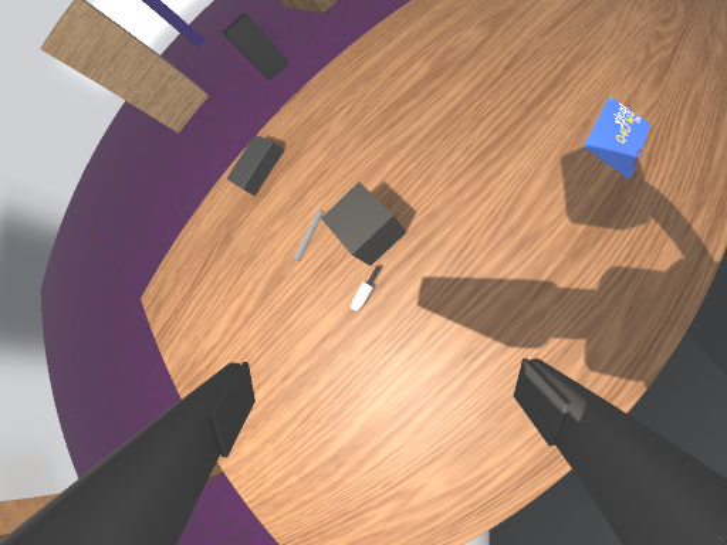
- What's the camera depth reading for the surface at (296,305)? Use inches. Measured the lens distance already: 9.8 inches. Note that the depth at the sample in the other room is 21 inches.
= 9.8
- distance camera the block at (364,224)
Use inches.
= 7.8
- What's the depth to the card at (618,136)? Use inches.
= 6.8
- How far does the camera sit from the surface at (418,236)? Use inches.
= 8.8
